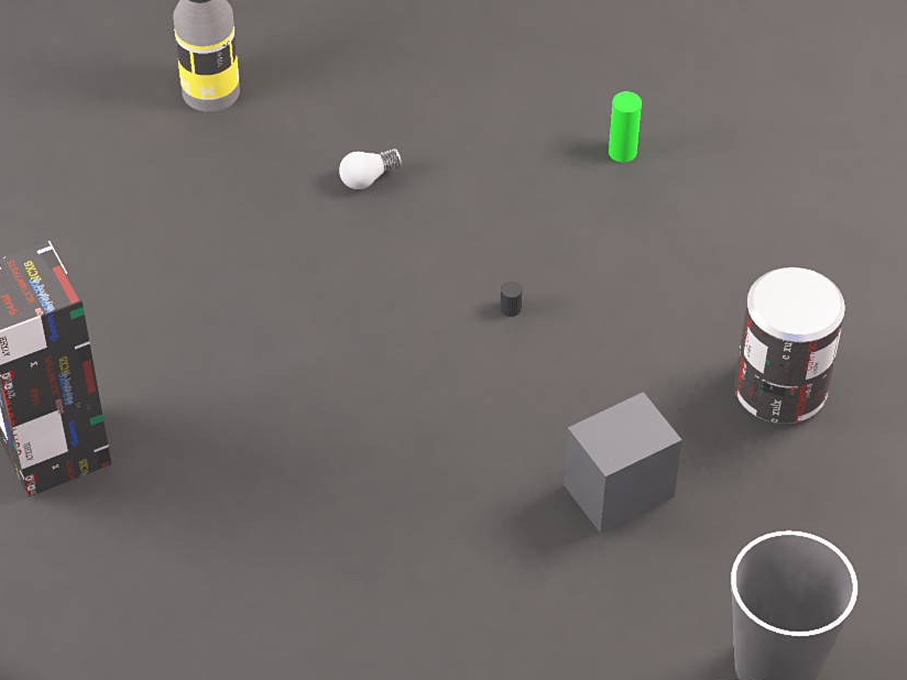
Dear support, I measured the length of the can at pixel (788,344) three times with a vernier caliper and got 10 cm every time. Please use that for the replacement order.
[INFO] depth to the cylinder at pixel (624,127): 164 cm
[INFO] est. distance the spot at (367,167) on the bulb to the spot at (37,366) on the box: 32 cm
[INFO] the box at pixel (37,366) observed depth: 142 cm
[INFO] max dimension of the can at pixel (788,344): 10 cm
